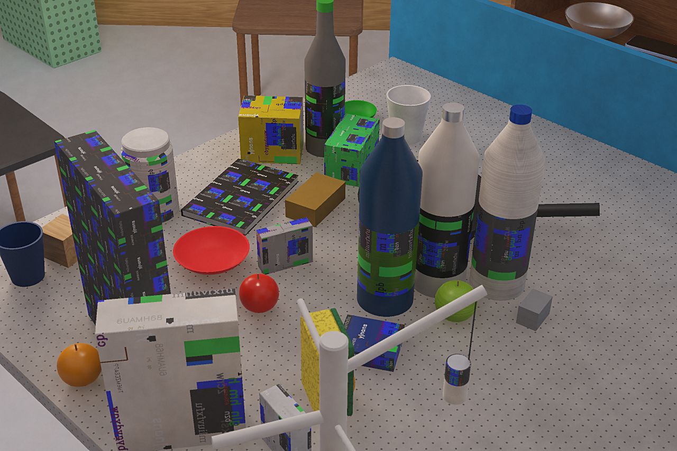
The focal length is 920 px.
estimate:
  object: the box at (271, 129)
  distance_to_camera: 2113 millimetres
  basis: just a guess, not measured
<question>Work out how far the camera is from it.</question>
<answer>The scene depth at the box at (271, 129) is 1709 millimetres.</answer>
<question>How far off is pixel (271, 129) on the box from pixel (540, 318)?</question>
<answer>Taking depth into account, pixel (271, 129) on the box and pixel (540, 318) are 627 millimetres apart.</answer>
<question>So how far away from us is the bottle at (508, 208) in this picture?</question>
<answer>Measured from the camera, the bottle at (508, 208) is 1331 millimetres away.</answer>
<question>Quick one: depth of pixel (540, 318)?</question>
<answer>Pixel (540, 318) has a depth from the camera of 1372 millimetres.</answer>
